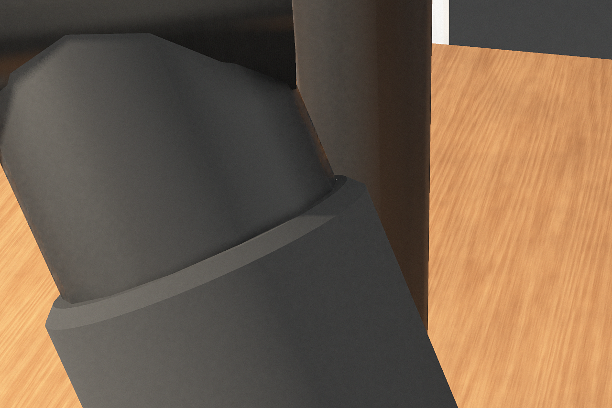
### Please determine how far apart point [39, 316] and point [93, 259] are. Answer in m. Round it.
0.92m

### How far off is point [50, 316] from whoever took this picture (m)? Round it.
0.24m

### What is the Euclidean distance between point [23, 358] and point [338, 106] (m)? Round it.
0.63m

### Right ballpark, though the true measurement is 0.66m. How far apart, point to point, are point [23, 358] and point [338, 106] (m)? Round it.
0.66m

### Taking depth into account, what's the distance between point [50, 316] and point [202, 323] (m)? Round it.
0.04m

